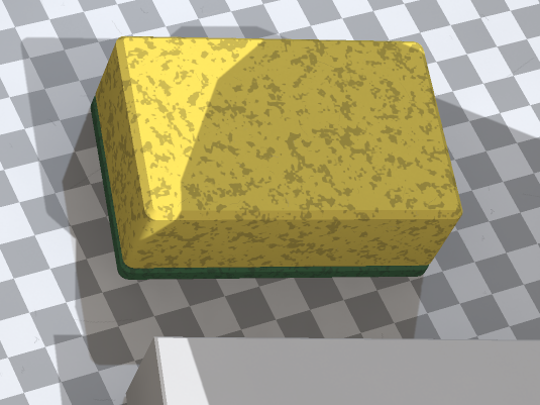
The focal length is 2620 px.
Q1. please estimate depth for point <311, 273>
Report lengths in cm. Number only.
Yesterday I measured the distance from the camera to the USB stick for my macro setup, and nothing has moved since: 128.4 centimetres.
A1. 80.9

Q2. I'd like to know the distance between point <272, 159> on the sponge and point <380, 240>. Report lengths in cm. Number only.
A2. 4.3

